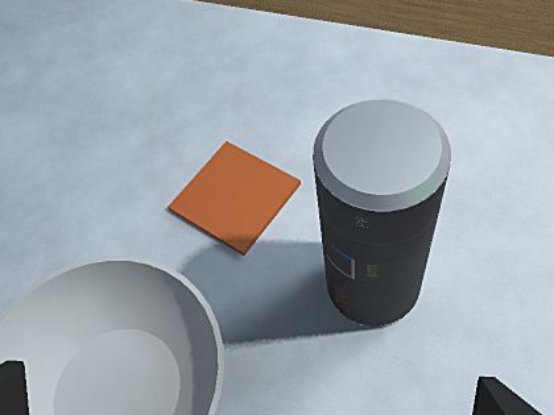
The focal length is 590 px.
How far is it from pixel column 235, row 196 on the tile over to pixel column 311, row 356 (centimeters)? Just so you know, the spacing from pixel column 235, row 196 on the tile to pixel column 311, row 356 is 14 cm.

14 cm

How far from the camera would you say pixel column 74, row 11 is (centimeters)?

61 cm

